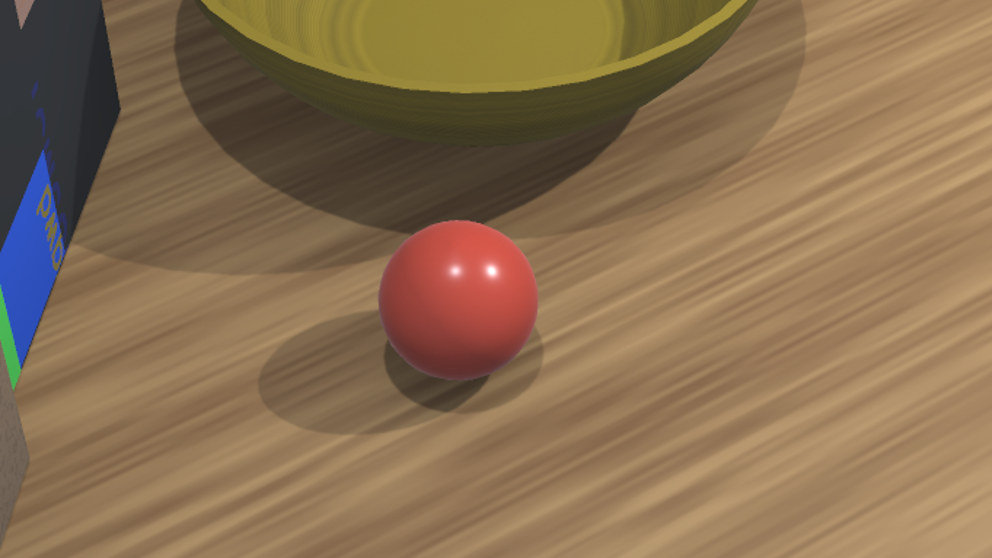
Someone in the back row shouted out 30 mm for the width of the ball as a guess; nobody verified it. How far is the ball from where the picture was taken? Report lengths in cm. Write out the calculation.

Real span ~ 3.3 cm
Endpoints: (402, 244), (514, 356)
Apparent span = sqrt((514 - 402)**2 + (356 - 244)**2) = 158 px
Focal length ~ 2270 px
Distance from the camera = focal length * real span / apparent span = 2270 * 3.3 / 158 = 47.4 cm
